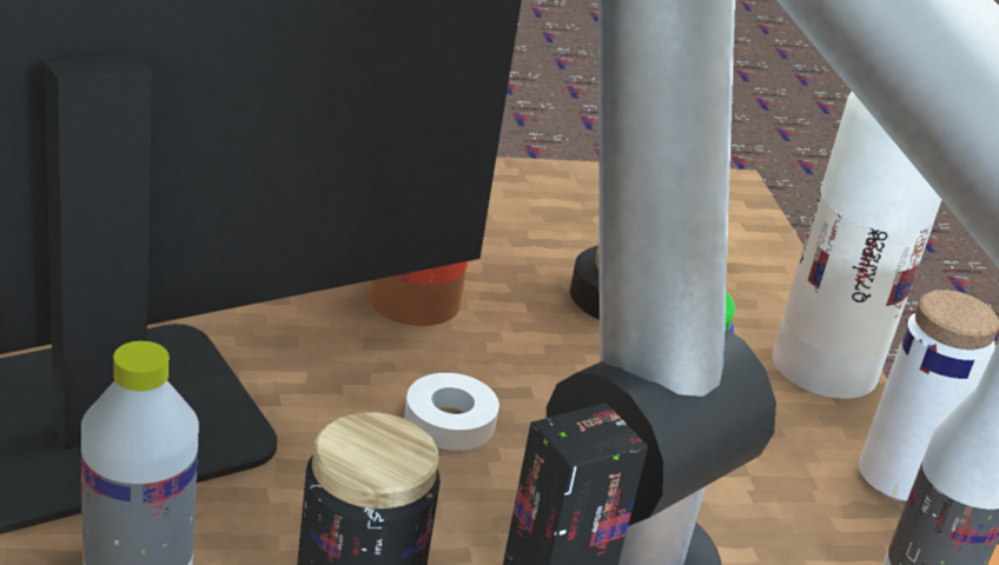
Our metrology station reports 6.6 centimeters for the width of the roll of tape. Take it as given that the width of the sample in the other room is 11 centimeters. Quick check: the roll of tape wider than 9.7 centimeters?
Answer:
No
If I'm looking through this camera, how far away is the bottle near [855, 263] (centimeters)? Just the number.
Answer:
110.2
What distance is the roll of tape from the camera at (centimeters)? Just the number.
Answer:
107.7
